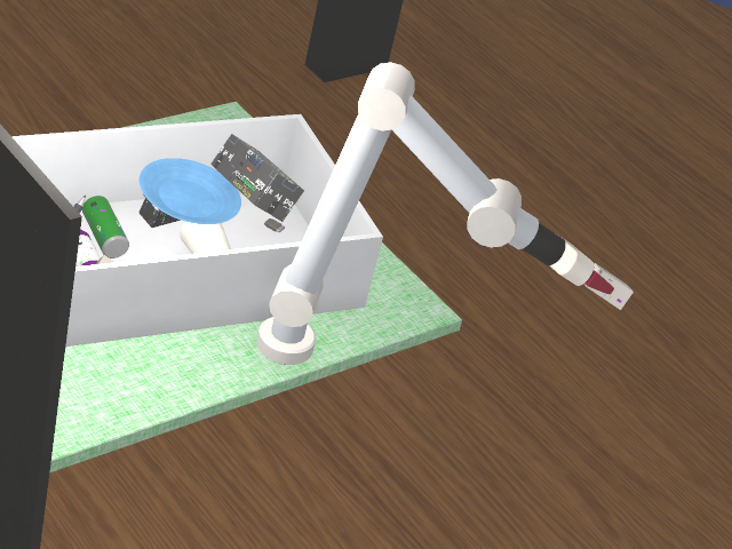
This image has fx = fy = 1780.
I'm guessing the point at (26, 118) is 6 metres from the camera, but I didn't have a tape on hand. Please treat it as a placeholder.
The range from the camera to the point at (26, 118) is 5.15 metres.
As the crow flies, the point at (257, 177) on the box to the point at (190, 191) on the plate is 0.15 metres.
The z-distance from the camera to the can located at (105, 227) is 3.31 metres.
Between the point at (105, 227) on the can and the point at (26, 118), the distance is 1.95 metres.
